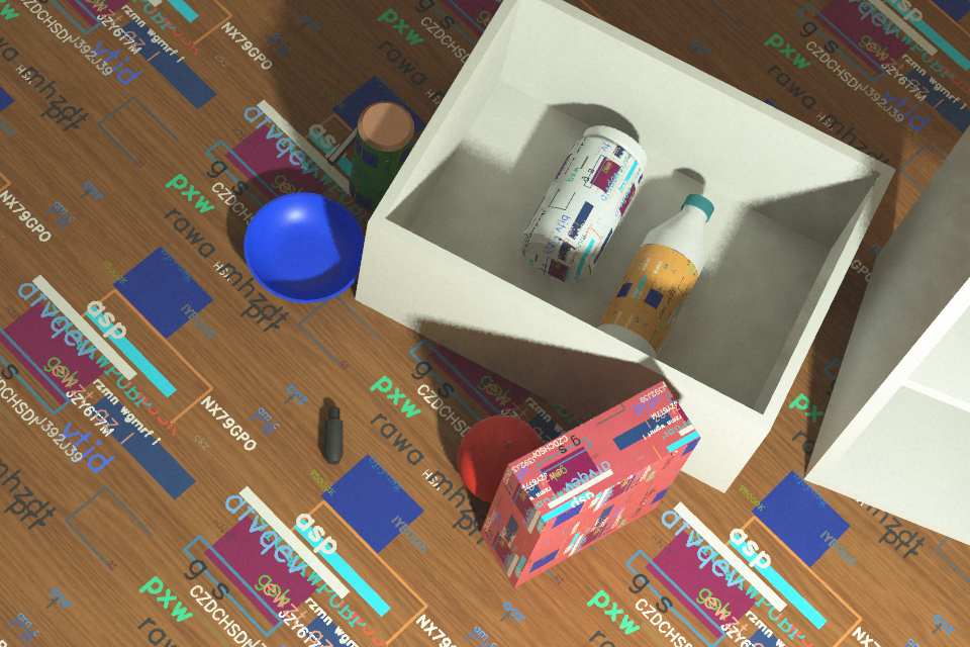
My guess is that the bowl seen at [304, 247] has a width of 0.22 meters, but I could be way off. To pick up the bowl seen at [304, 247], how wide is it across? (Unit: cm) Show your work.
Distance ≈ 197.2 cm
Opposite edges: (244, 237), (361, 257)
Span in the image = √((361 - 244)² + (257 - 237)²) = 119 px
Focal length ≈ 2050 px
True span = distance · span in the image / focal length = 197.2 · 119 / 2050 = 11.4 cm
